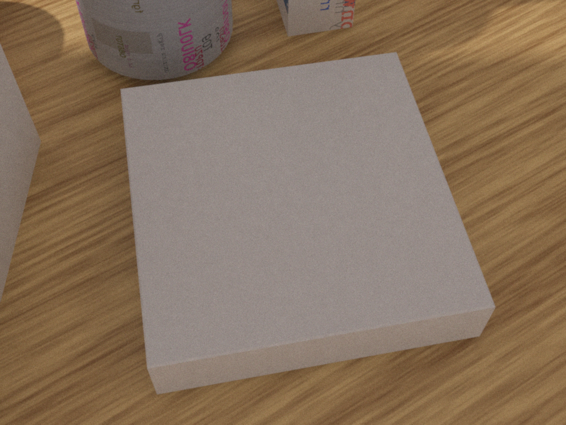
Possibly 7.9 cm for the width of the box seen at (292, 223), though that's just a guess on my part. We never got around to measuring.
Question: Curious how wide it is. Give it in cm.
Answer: Around 13.1 cm.

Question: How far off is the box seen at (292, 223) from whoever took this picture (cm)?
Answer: Around 29.9 cm.

